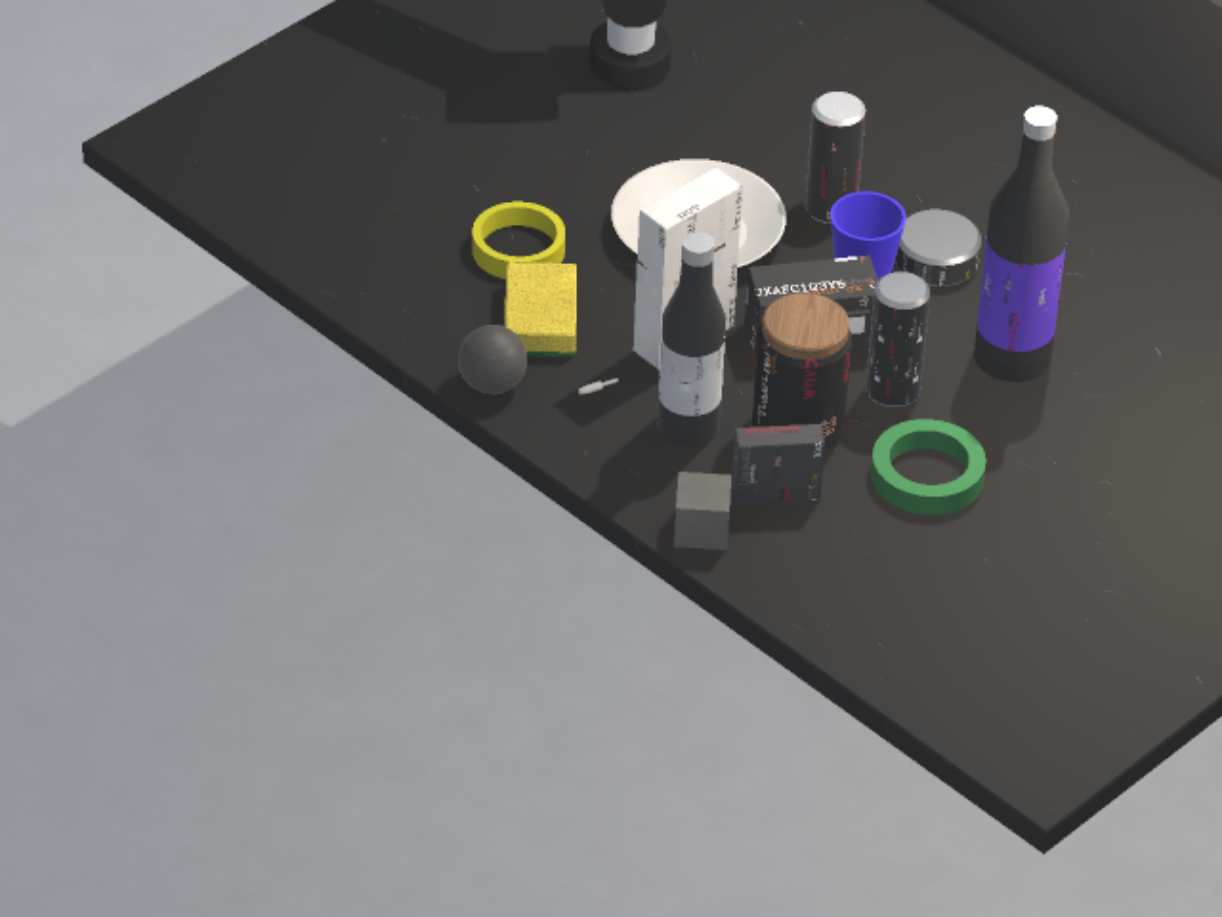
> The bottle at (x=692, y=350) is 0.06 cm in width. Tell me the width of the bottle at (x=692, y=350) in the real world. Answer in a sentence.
I think there's been a mix-up: it looks like 0.06 m, not 0.06 cm.
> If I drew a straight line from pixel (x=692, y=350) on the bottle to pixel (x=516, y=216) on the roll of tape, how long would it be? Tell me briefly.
Estimated: 0.38 m.
